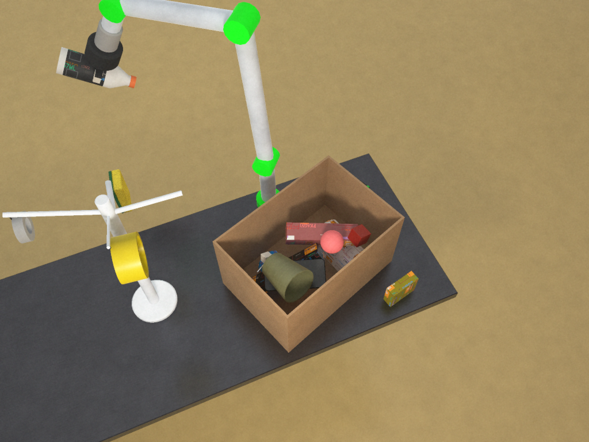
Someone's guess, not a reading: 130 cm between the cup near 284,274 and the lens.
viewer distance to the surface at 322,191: 153 cm
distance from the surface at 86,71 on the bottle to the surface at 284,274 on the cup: 69 cm
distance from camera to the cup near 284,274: 125 cm
